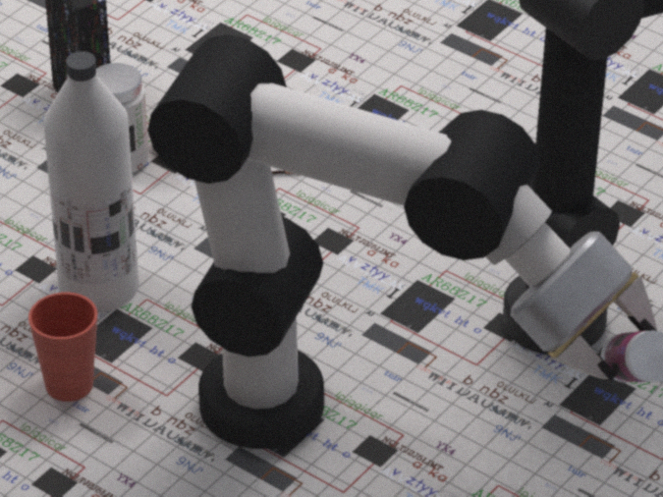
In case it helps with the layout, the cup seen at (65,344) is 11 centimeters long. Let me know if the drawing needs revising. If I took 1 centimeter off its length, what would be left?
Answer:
10 centimeters.
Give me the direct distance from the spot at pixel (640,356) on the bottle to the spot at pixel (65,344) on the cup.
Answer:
60 centimeters.
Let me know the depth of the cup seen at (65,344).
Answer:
299 centimeters.
